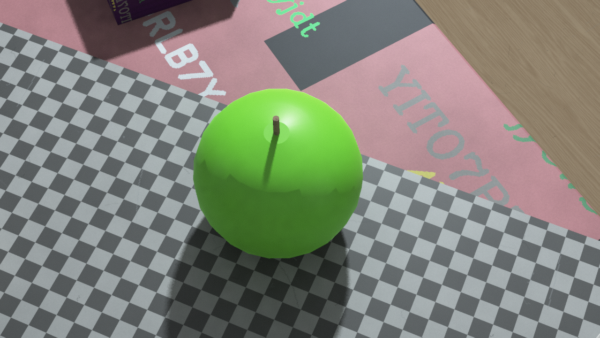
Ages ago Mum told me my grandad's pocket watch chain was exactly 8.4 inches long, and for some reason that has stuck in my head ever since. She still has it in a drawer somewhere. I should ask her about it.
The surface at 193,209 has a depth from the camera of 16.6 inches.
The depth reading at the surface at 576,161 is 45.3 inches.
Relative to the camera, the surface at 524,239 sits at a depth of 16.3 inches.
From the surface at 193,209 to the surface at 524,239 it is 5.6 inches.
